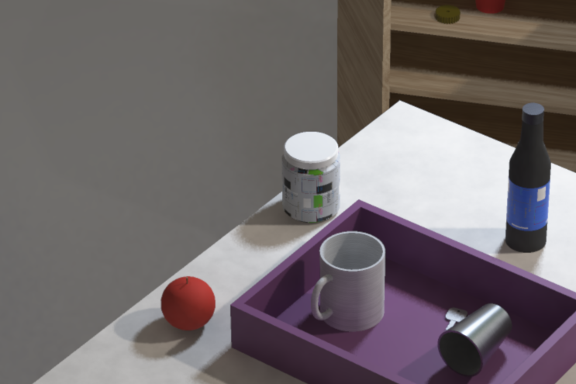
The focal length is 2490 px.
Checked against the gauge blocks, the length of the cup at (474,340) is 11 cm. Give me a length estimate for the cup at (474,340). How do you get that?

True size = 11.0 cm (given)
Answer: 11.0 cm
